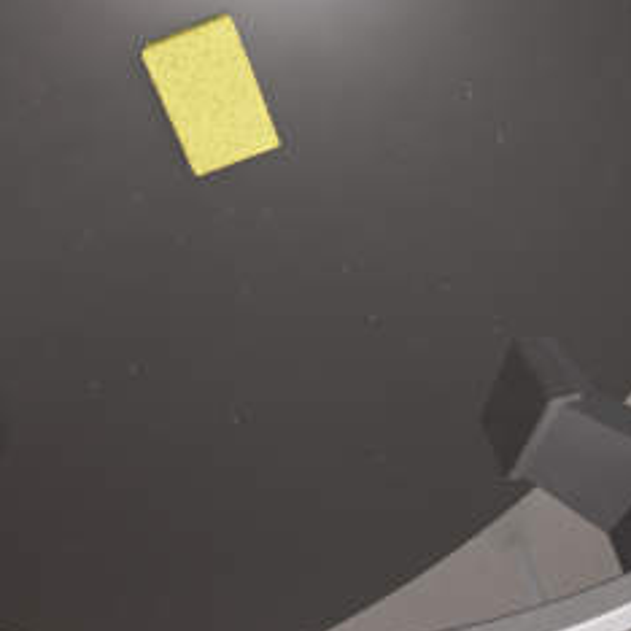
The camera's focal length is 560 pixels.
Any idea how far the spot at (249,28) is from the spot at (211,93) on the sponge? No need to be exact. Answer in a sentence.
I get 0.05 m.
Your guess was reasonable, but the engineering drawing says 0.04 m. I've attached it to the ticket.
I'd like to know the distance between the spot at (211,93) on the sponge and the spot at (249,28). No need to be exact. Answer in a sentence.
The answer is 0.04 m.
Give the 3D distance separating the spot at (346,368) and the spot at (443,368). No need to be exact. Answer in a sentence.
I get 0.08 m.
